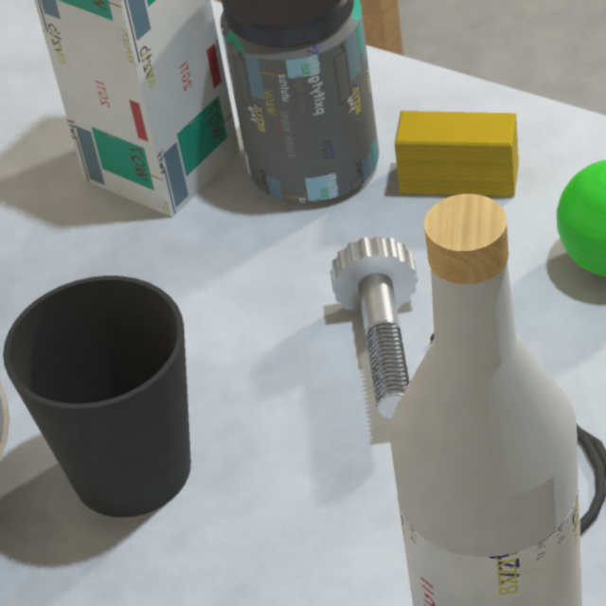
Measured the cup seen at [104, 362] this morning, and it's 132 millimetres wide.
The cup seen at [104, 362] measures 132 millimetres across.
